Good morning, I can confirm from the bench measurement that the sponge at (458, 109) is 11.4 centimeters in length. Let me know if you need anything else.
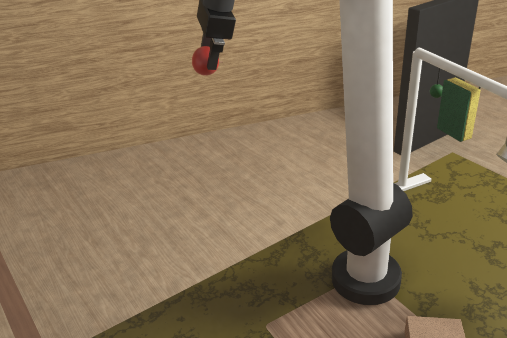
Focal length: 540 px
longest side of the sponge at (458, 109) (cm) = 11.4
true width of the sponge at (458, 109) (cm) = 7.3
